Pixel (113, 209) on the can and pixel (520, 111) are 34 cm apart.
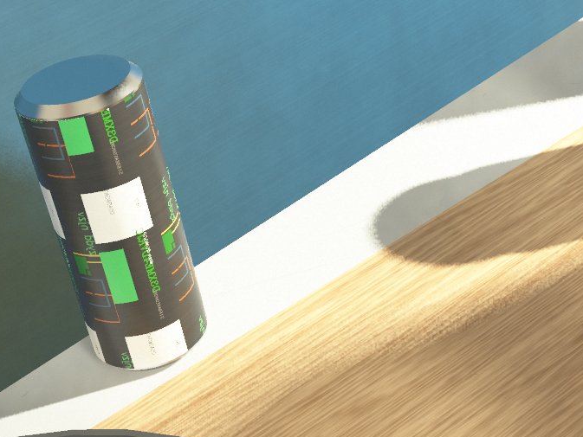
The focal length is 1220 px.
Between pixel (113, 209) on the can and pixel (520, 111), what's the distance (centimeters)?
34 cm

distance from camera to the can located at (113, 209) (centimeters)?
Approximately 59.3 cm

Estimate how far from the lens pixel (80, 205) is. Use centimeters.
Approximately 59.2 cm

